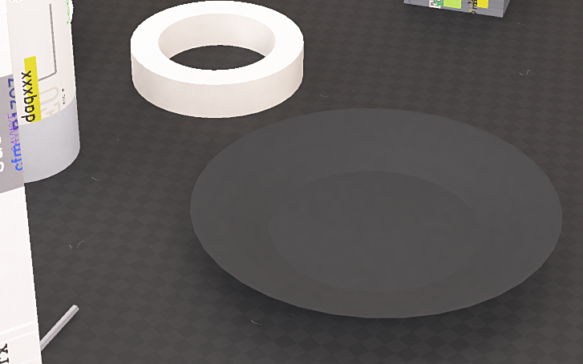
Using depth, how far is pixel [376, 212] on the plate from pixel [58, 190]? 18.7 centimetres
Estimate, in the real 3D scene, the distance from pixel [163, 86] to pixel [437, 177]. 18.7 centimetres
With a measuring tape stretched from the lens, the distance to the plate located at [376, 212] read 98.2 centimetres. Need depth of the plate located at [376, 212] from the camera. 98.2 centimetres
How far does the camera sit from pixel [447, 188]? 100.2 centimetres
